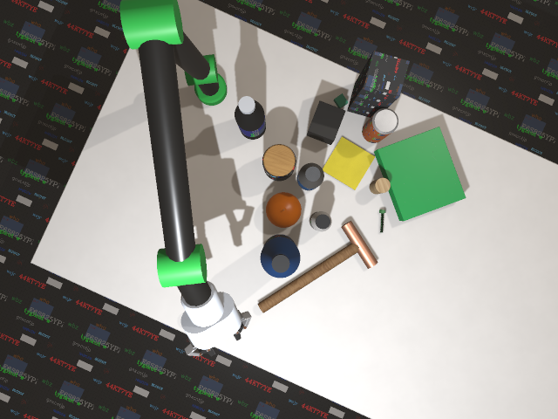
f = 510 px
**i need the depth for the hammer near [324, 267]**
112.9cm

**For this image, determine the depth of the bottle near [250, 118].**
97.9cm

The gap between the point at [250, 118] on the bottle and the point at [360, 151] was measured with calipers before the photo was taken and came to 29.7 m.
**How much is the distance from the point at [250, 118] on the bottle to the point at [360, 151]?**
I think there's been a mix-up: it looks like 29.7cm, not 29.7 m.

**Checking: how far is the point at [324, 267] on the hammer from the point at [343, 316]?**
12.4cm

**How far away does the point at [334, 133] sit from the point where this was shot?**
109cm

